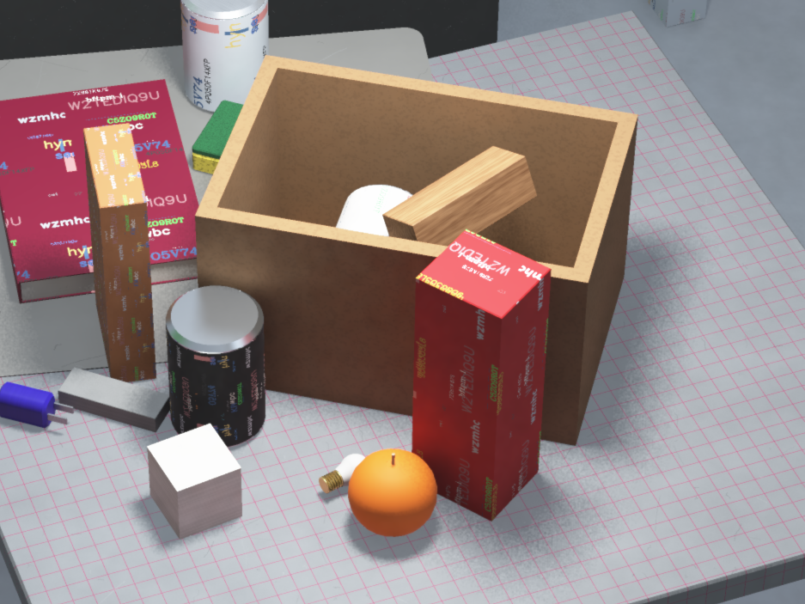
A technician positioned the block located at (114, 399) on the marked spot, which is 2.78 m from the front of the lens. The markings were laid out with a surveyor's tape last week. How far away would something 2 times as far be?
5.56 m
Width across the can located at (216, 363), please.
about 0.08 m
